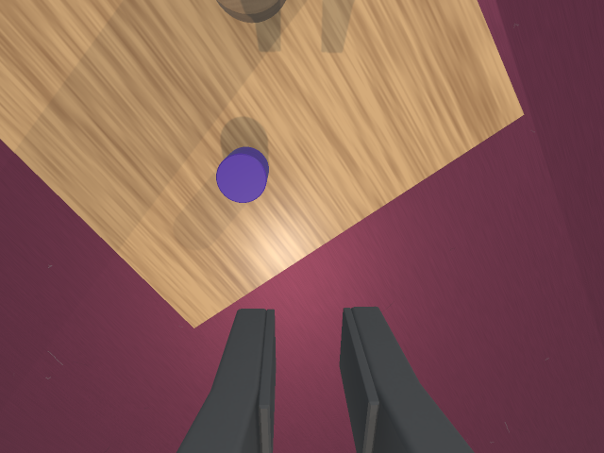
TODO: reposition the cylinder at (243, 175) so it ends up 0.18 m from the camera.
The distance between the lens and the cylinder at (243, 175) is 0.22 m.
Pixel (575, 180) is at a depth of 0.27 m.
